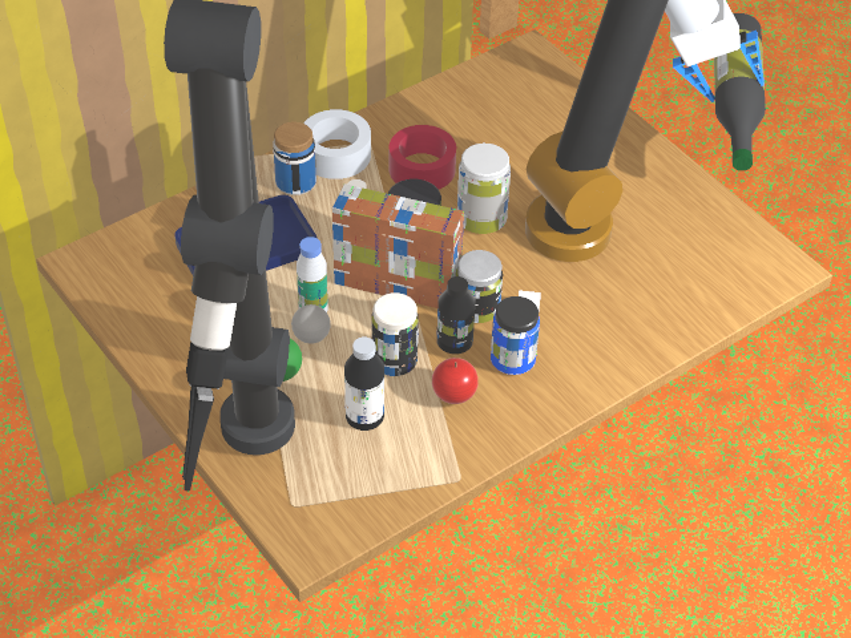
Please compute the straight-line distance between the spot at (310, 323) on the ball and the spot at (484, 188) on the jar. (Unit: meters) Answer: 0.35 metres.
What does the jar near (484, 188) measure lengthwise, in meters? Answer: 0.14 metres.
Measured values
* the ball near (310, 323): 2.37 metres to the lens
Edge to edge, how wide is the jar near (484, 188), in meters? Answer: 0.07 metres.
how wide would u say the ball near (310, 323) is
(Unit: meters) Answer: 0.05 metres.
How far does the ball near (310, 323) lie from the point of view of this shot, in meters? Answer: 2.37 metres.
